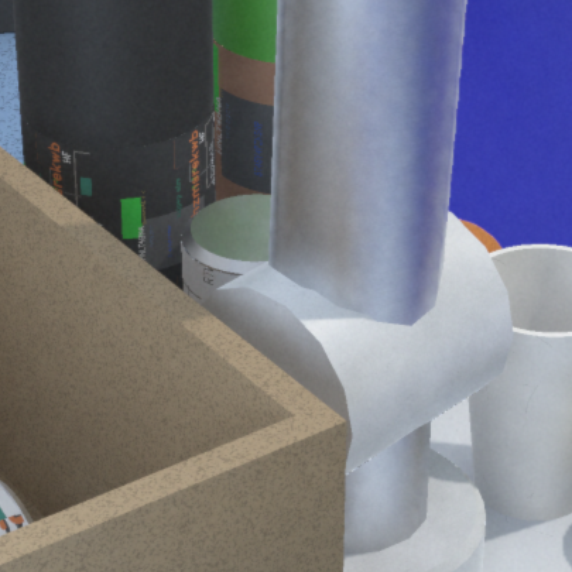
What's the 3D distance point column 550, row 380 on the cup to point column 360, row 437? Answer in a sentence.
The distance is about 12.5 cm.
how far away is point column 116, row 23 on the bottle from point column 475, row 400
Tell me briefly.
approx 22.8 cm
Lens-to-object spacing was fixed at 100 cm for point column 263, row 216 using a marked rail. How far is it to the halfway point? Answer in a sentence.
It works out to 50 cm.
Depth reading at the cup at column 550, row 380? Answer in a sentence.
The depth is 96.3 cm.
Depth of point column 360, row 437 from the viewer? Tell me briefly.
87.5 cm from the camera.
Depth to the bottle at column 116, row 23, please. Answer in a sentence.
It's 95.5 cm away.
